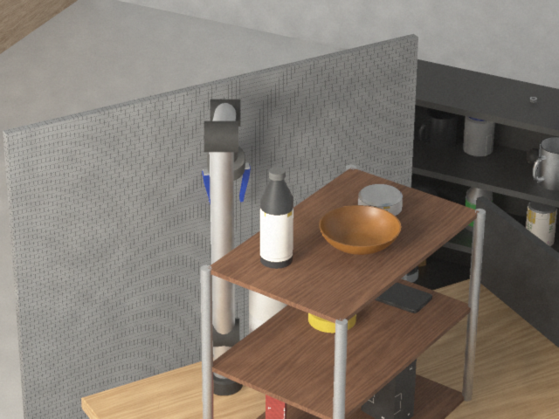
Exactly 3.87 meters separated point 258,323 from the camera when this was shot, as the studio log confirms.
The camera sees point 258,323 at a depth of 3.87 meters.
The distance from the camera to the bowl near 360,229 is 3.6 meters.
